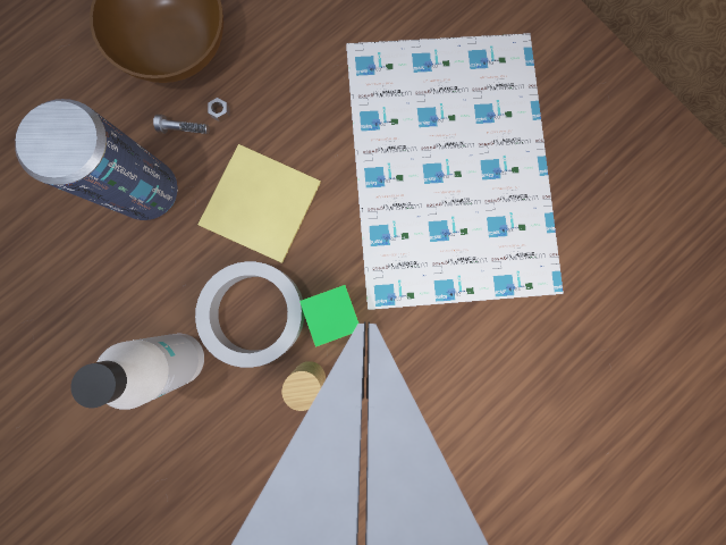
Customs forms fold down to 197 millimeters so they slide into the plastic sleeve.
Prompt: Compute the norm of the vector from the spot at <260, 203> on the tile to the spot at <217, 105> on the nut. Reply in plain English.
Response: I get 119 millimeters.

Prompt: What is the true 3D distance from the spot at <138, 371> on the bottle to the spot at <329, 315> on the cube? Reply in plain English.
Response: 156 millimeters or so.

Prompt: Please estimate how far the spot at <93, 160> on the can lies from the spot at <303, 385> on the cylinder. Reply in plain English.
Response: Straight line: 238 millimeters.

